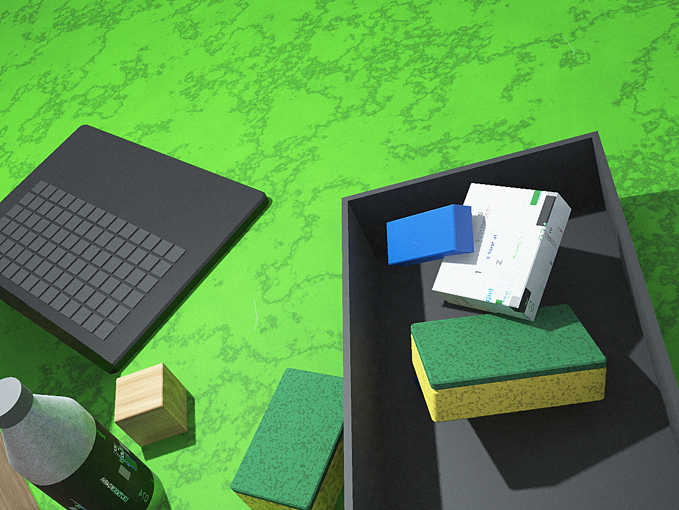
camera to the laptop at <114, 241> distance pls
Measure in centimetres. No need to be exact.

85cm

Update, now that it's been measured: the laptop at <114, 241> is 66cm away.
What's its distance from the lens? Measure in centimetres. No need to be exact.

66cm

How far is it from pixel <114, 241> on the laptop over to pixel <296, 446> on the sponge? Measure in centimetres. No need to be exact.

27cm

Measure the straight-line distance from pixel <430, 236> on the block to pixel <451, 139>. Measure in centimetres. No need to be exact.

16cm

